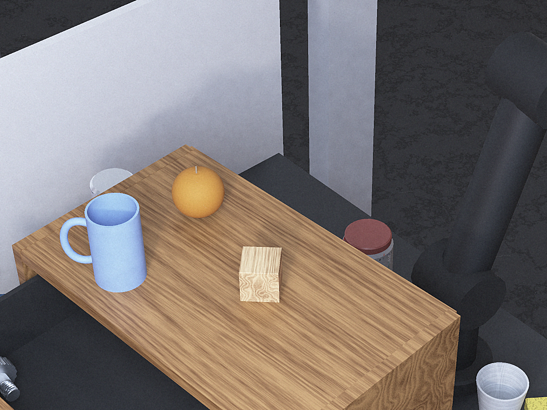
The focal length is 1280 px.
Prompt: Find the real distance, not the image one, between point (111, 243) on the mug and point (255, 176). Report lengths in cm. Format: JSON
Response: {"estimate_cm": 95}

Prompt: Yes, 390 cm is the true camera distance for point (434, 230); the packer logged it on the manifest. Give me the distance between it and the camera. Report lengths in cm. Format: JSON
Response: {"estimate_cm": 390}

